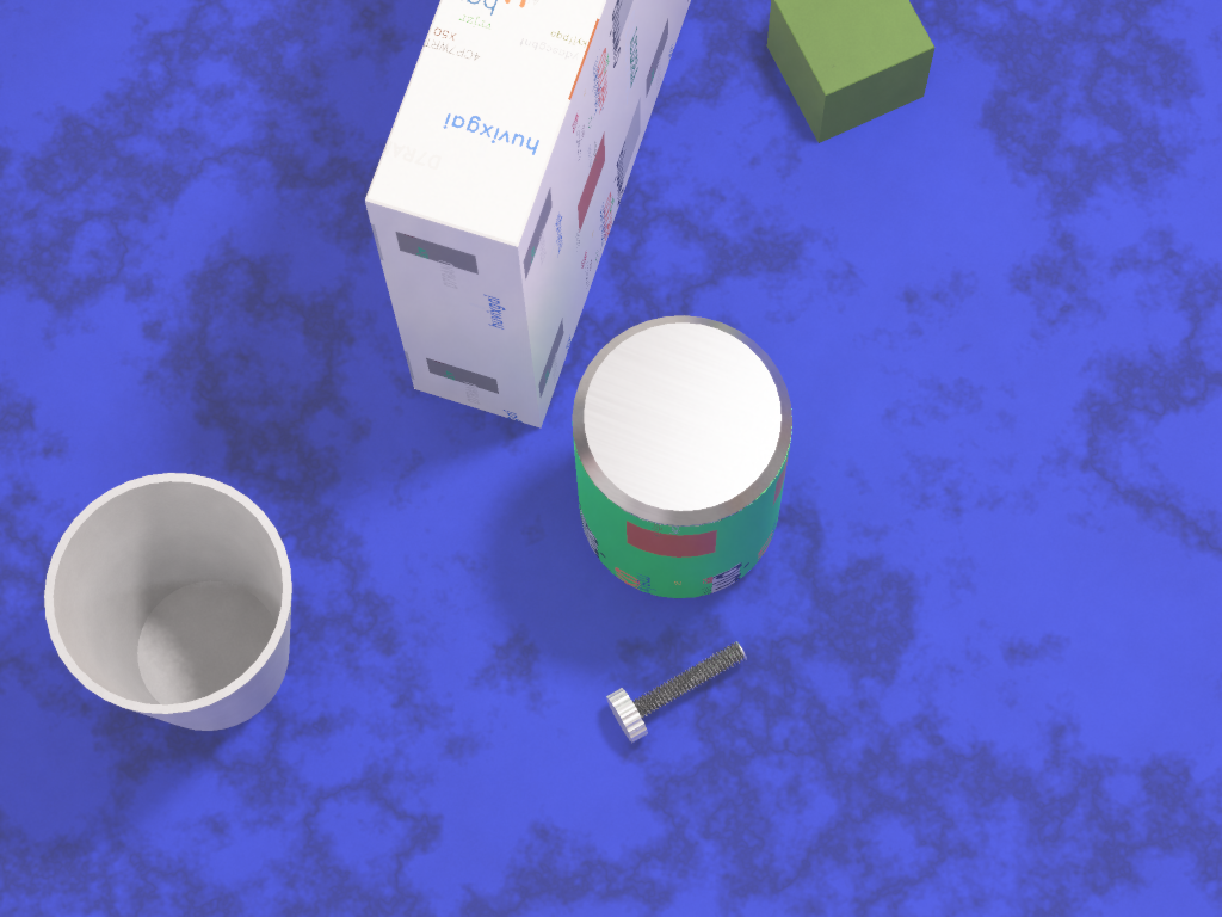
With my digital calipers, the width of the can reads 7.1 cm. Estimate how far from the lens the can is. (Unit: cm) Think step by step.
Physical size ≈ 7.1 cm (from the question)
Opposite edges: (575, 456), (788, 456)
Size in the image = 788 - 575 = 213 px
Focal length ≈ 2780 px
Depth = focal length · physical size / size in the image = 2780 · 7.1 / 213 = 92.7 cm
